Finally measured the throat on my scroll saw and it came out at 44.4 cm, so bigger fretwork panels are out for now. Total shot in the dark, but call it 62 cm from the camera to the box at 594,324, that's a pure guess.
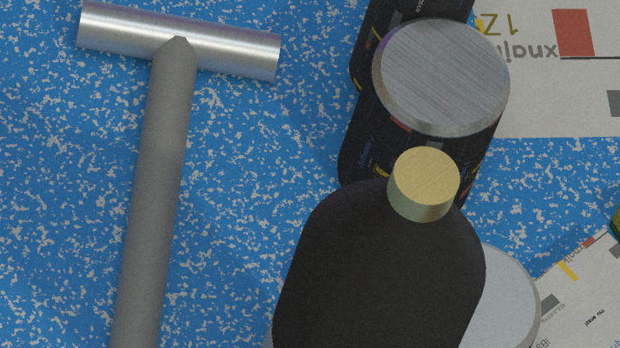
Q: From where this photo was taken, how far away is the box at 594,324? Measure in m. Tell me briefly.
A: Around 1.81 m.
